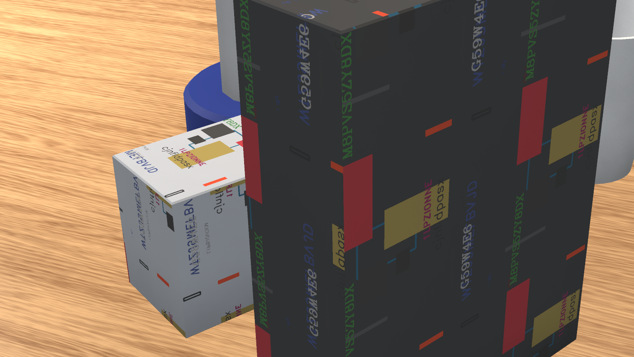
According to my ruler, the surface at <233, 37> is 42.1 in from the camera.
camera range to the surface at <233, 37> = 42.1 in
